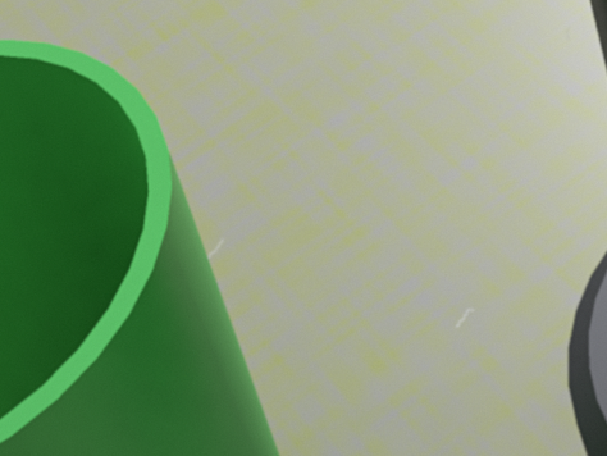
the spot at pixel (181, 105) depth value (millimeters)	372
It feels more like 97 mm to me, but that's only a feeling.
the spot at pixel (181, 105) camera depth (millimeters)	372
